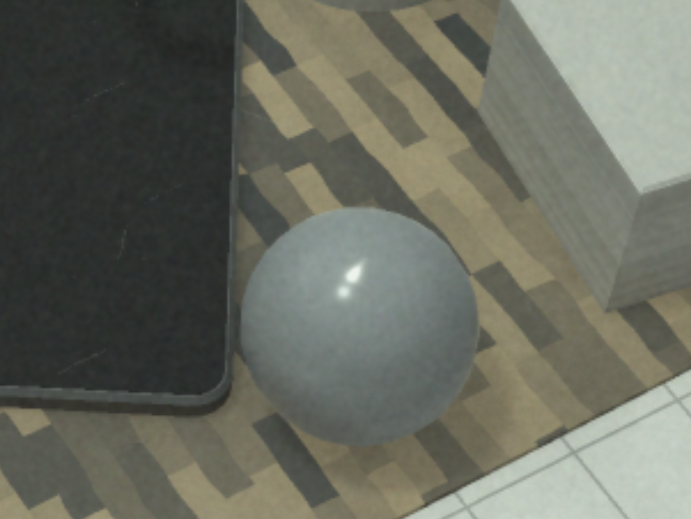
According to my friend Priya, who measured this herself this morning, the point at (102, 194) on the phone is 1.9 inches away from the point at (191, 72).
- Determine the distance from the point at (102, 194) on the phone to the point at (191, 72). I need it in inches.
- 1.9 inches
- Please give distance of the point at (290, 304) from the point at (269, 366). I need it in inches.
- 0.6 inches
